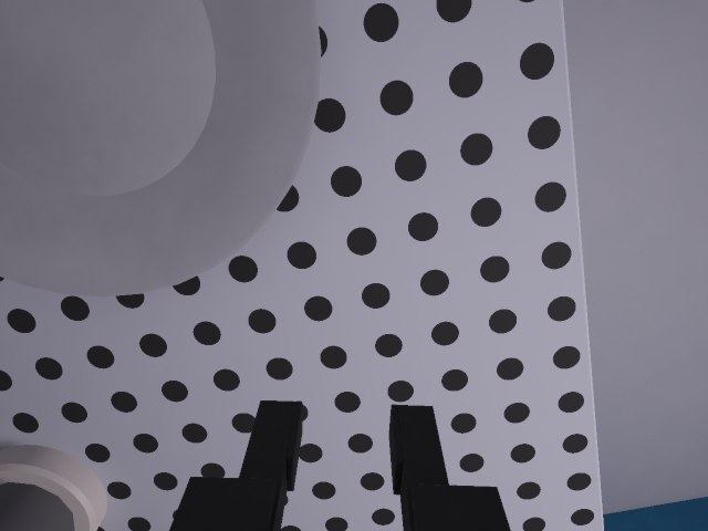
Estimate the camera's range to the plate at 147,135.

The plate at 147,135 sits about 10.1 inches away.

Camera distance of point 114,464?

Estimated at 13.7 inches.

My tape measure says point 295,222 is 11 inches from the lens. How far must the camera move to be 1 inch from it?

That would be 10 inches.

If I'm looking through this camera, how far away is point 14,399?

That's 12.8 inches.

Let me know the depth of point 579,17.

33.7 inches.

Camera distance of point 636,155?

Depth: 37.2 inches.

